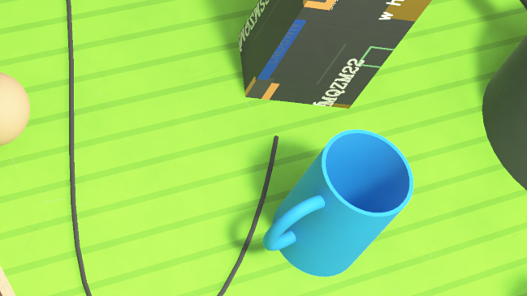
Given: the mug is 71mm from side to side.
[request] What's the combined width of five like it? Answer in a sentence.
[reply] Going by the figure you gave, it's 355mm.
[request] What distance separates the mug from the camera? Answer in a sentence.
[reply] Along the camera's viewing axis, the mug is 1070mm out.
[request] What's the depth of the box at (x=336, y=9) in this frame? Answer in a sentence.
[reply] The depth of the box at (x=336, y=9) is 1104mm.
